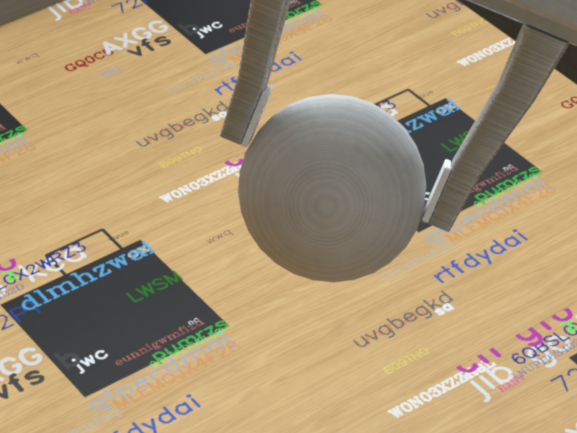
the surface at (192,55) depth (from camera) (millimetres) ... 2420
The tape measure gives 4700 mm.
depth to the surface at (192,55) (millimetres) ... 4700
